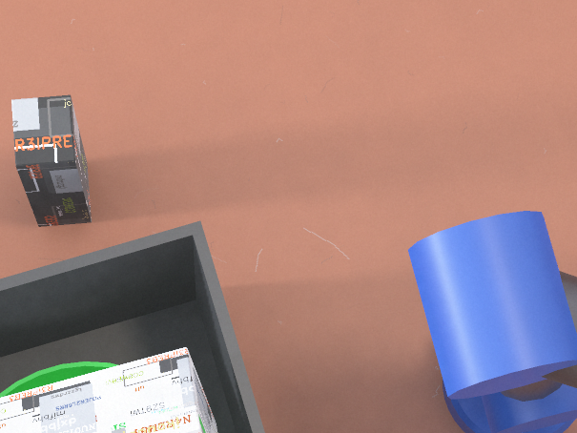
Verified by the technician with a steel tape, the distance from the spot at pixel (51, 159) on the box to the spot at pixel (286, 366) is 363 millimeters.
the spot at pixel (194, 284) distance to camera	1992 millimeters
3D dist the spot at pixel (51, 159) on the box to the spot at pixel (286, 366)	363 millimeters
